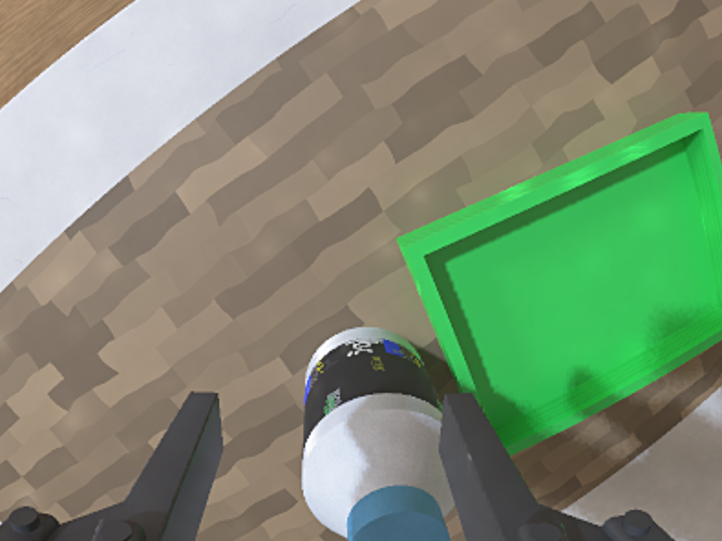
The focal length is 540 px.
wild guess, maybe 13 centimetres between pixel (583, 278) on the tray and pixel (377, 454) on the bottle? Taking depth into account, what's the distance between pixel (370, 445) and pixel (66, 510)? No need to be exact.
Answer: 22 centimetres
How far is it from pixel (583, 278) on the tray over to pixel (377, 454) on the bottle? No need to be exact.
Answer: 15 centimetres
